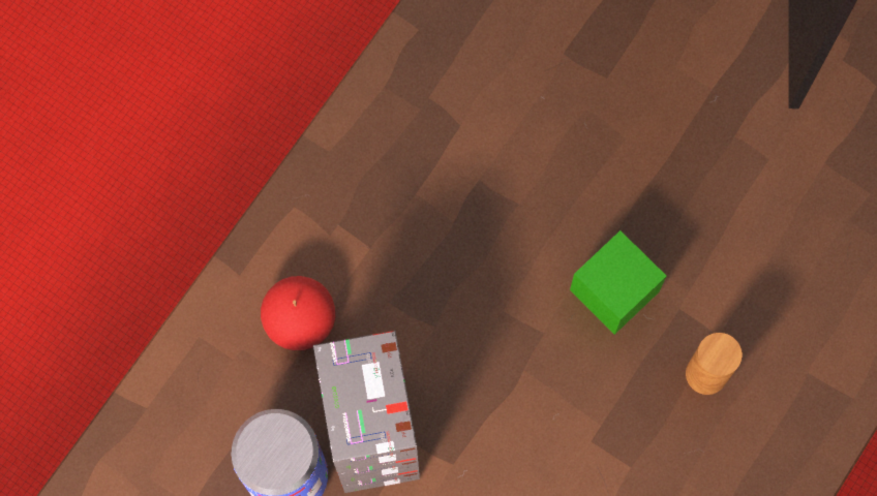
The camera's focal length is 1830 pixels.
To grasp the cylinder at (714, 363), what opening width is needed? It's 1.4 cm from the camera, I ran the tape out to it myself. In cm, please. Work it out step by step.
1.4 cm can't be right, so I'll go by the picture.
Distance from the camera ≈ 143.8 cm
Opposite edges: (694, 352), (731, 374)
Size in pixels = sqrt((731 - 694)^2 + (374 - 352)^2) = 43 px
True size = distance from the camera * size in pixels / focal length = 143.8 * 43 / 1830 = 3.4 cm
